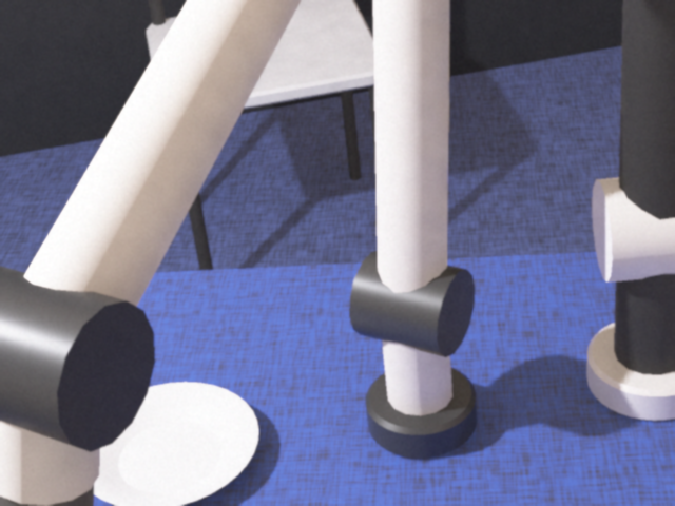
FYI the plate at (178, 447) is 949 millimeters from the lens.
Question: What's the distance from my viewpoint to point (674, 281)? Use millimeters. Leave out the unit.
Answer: 882

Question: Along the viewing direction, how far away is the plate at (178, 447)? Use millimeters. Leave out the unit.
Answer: 949

